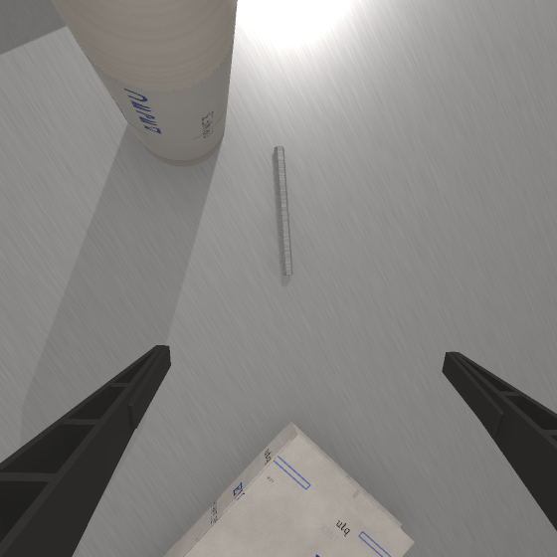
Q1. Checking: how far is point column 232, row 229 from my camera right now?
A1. ~22.1 cm

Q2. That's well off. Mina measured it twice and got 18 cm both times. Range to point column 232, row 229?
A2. 18 cm

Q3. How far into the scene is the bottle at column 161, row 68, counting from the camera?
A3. ~8.3 cm

